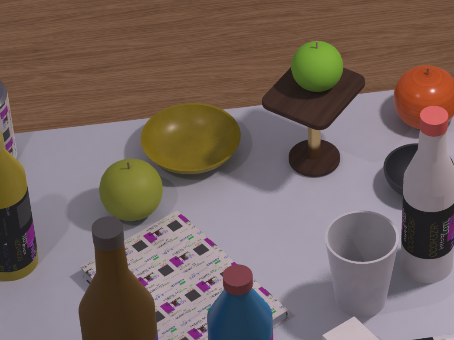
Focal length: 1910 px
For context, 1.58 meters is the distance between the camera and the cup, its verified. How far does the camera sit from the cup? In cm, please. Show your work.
Distance ≈ 158.0 cm, as given
So the depth is 158.0 cm.
